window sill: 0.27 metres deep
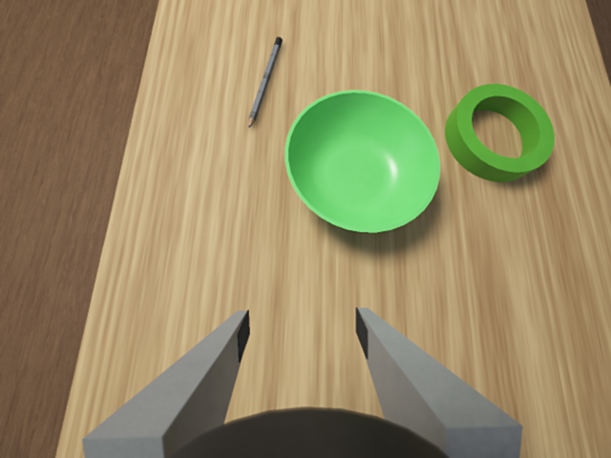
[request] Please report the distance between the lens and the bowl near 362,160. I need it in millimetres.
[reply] The depth is 310mm.
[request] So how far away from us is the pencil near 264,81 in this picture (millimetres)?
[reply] The camera is 323mm from the pencil near 264,81.
